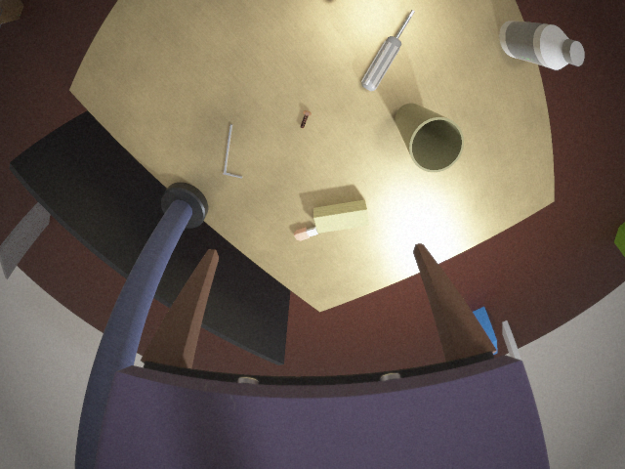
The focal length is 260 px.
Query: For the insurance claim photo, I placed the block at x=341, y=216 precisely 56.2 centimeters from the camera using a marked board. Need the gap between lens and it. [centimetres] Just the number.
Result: 56.2
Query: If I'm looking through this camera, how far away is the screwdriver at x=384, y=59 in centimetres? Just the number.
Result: 34.9
